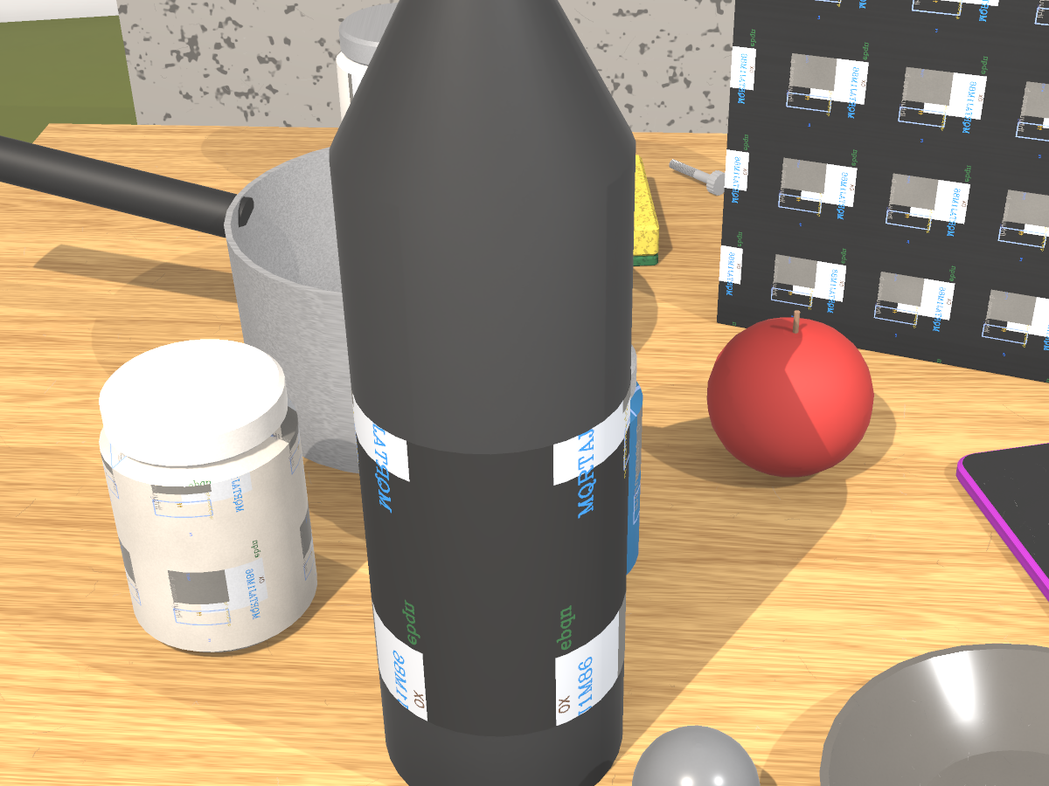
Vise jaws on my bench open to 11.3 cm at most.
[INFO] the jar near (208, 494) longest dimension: 12.1 cm
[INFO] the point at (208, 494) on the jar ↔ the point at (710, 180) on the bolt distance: 46.9 cm
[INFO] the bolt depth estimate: 92.7 cm
